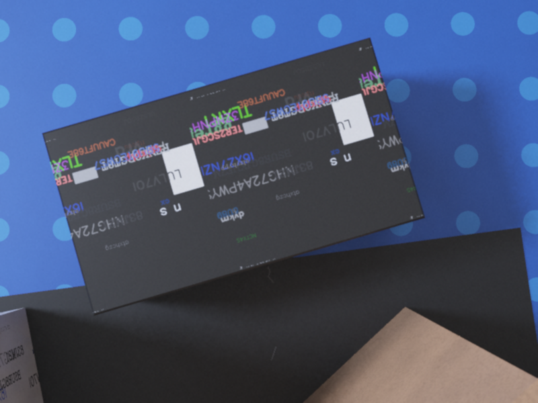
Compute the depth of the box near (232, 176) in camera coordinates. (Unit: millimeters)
280 millimeters

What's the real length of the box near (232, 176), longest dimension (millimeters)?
131 millimeters

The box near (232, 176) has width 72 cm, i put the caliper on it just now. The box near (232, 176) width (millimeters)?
About 72 millimeters, going by the photo. Is 72 cm a typo?

